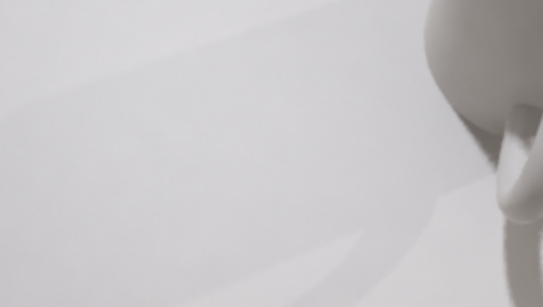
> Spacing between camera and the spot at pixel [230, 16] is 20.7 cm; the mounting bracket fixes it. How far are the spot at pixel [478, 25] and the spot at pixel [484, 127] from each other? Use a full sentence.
The segment joining the spot at pixel [478, 25] and the spot at pixel [484, 127] has a length of 3.9 cm.
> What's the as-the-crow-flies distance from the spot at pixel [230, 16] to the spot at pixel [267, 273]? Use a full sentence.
The Euclidean distance from the spot at pixel [230, 16] to the spot at pixel [267, 273] measures 7 cm.
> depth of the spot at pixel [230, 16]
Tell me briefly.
The spot at pixel [230, 16] sits 20.7 cm from the camera.
